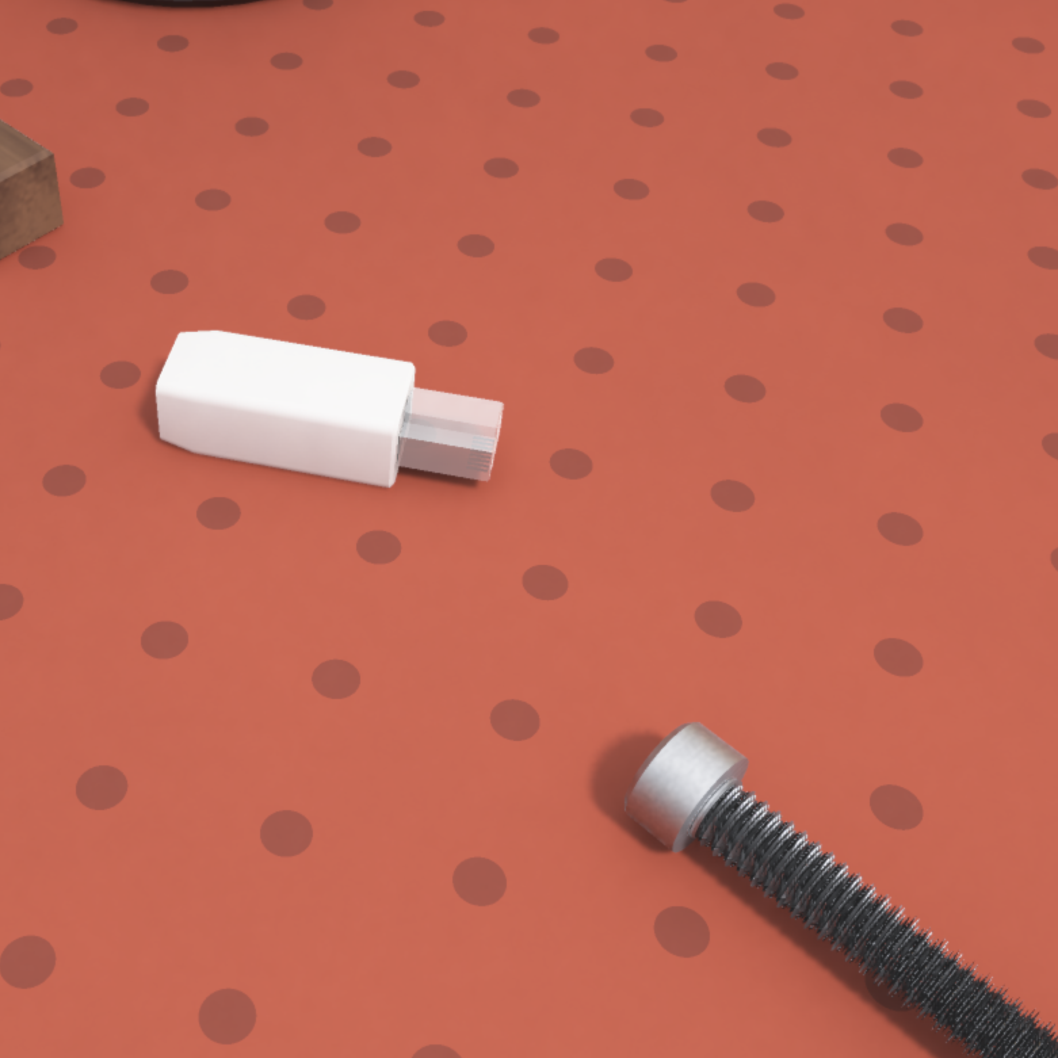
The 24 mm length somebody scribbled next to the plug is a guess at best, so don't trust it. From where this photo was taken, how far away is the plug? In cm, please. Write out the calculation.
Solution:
Physical size ≈ 5.4 cm
Edge pixels: (157, 382), (496, 442)
Size in the image = √((496 − 157)² + (442 − 382)²) = 344 px
Focal length ≈ 1490 px
Depth = focal length × physical size ÷ size in the image = 1490 × 5.4 ÷ 344 = 23.4 cm
